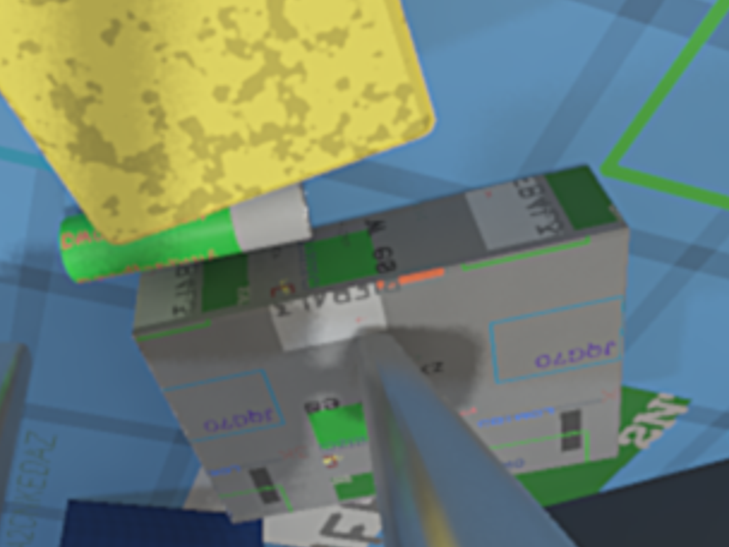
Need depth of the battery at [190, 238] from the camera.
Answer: 14.8 centimetres
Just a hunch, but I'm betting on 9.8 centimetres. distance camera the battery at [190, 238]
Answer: 14.8 centimetres
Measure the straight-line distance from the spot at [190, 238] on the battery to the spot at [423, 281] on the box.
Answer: 4.6 centimetres
